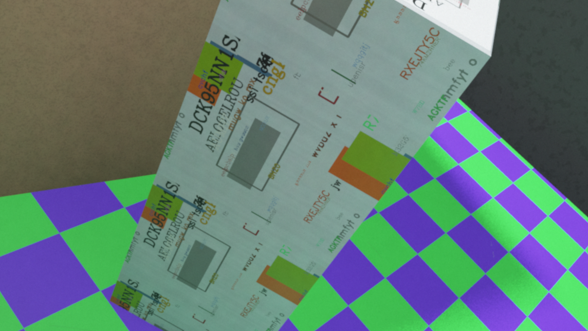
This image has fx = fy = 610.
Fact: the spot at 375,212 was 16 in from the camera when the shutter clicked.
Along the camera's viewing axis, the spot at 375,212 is 16 in out.
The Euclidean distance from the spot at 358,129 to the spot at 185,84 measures 5.6 in.
